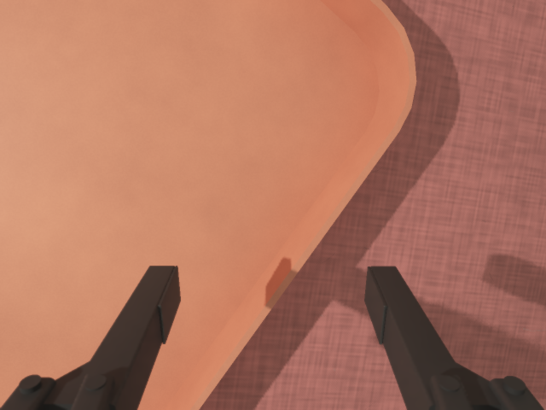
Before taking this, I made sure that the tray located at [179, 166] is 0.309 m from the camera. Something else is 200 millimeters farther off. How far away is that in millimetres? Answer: 509
